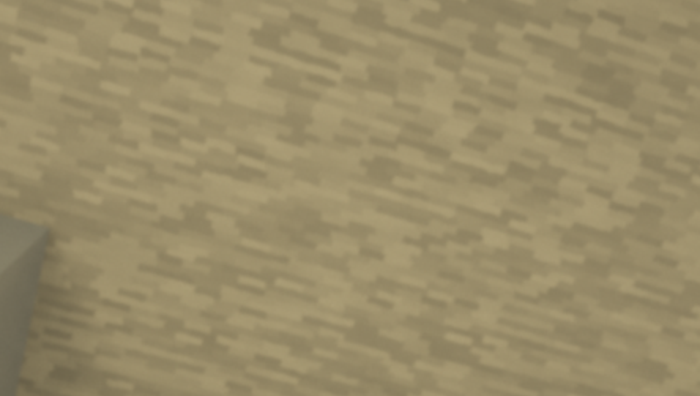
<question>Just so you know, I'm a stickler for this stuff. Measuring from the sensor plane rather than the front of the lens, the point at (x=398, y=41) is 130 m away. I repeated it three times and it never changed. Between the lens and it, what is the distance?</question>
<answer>About 1.025 m, going by the photo. Is 130 m a typo?</answer>
